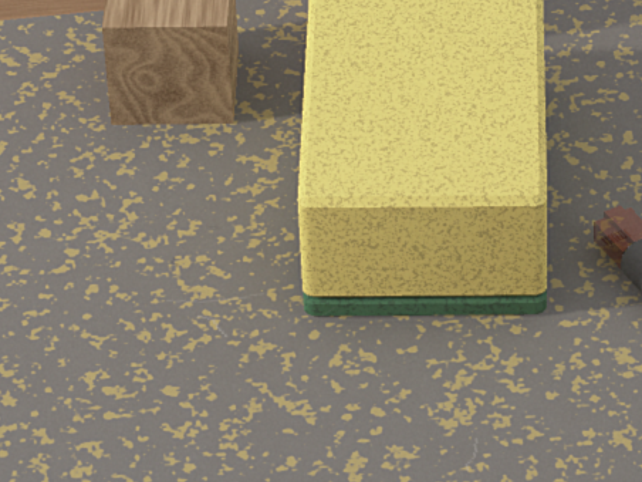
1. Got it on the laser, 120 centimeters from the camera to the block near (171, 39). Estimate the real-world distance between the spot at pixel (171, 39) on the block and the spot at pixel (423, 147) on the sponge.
10.6 centimeters
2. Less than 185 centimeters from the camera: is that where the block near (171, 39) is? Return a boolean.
true
